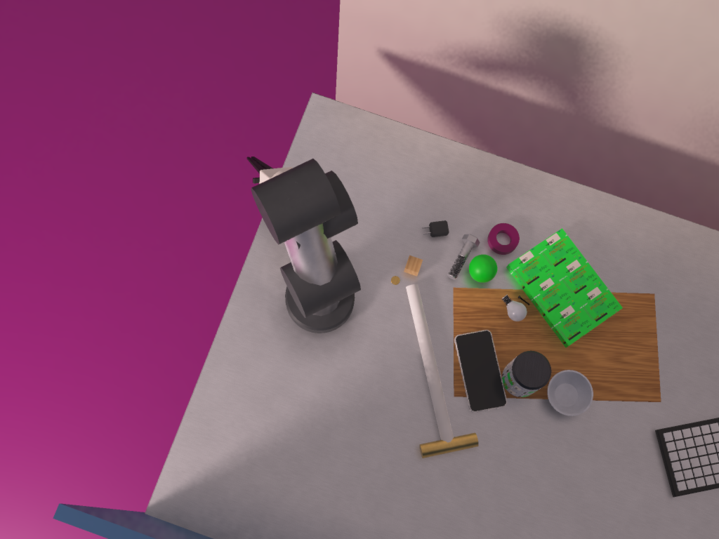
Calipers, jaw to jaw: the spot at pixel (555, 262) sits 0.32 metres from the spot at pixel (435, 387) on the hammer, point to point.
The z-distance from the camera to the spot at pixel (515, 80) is 1.93 metres.
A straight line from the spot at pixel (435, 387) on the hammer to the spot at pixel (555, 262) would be 0.32 metres long.
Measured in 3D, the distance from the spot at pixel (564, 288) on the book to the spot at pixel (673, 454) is 0.34 metres.
